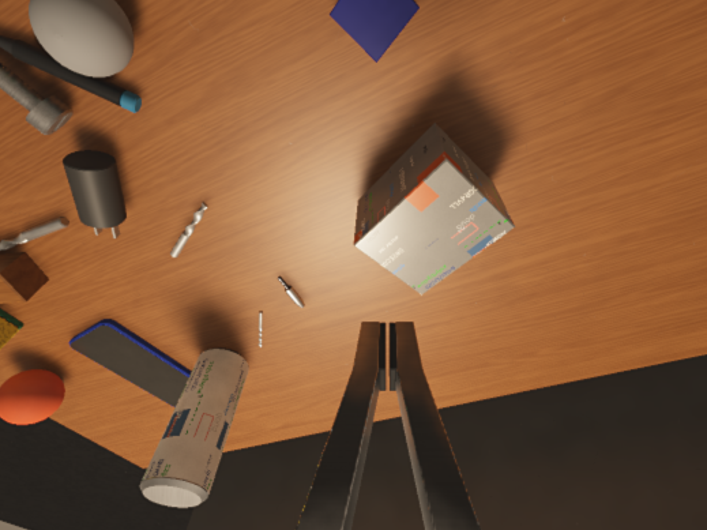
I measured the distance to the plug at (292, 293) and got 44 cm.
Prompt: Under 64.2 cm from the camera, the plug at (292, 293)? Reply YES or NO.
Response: YES

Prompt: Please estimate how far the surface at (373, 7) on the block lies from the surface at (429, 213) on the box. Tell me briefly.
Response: I get 13.7 cm.

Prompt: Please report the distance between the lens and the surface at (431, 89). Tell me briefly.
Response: It's 30.3 cm away.

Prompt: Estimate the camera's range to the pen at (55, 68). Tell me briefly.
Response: 30.1 cm.

